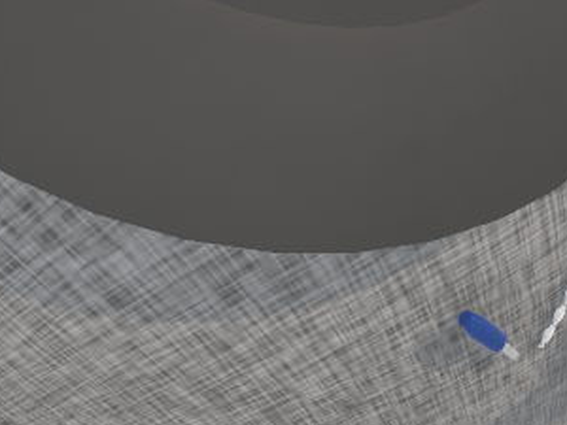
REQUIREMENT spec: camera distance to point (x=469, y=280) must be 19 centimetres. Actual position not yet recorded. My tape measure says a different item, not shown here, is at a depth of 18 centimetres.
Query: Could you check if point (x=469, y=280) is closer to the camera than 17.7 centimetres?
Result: yes
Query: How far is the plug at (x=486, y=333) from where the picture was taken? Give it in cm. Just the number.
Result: 15.2
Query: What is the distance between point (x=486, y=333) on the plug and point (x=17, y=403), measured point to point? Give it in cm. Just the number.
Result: 17.7
